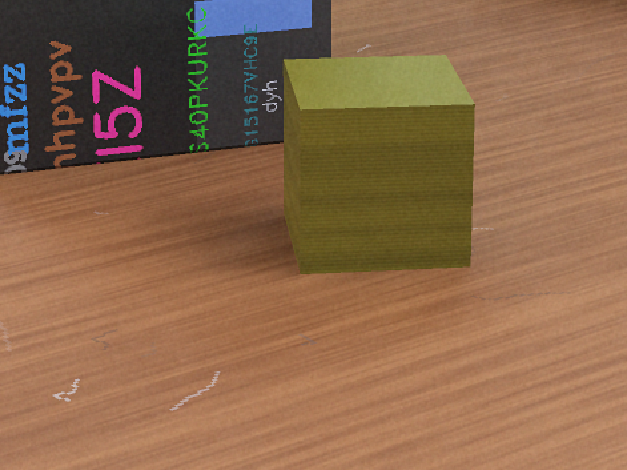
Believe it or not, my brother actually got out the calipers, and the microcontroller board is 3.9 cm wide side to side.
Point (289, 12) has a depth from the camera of 37 cm.
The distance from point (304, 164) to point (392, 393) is 5 cm.
